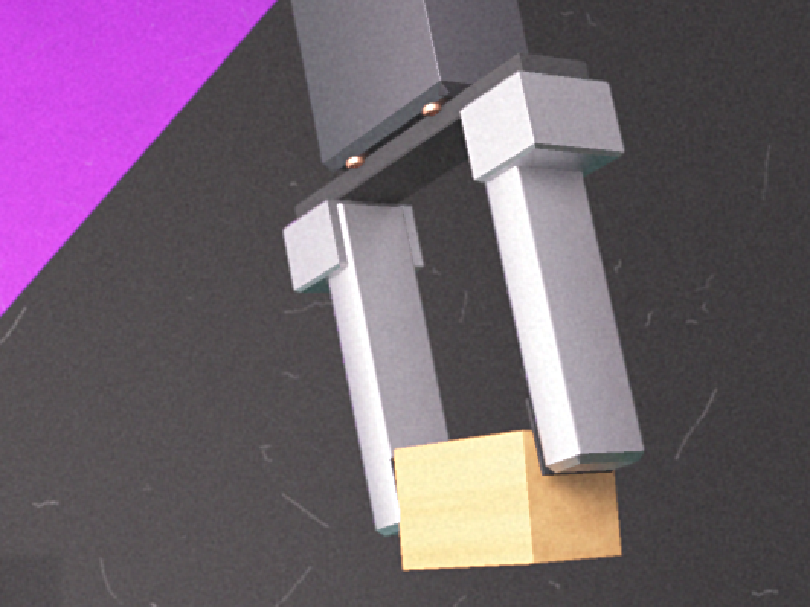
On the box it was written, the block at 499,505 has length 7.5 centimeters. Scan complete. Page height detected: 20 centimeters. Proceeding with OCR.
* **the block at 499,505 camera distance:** 53.7 centimeters
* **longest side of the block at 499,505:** 7.5 centimeters
